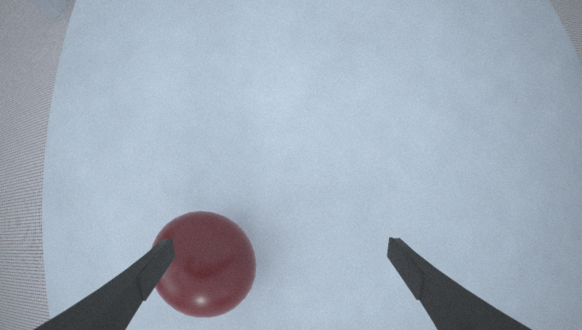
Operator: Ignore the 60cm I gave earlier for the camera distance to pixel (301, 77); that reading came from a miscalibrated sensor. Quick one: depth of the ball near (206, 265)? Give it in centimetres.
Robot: 16cm, roughly.
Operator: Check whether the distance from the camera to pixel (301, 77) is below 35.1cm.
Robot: Yes
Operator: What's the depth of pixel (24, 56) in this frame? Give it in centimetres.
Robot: Roughly 122.8cm.
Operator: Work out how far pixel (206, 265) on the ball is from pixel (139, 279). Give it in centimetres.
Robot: Straight line: 6.3cm.
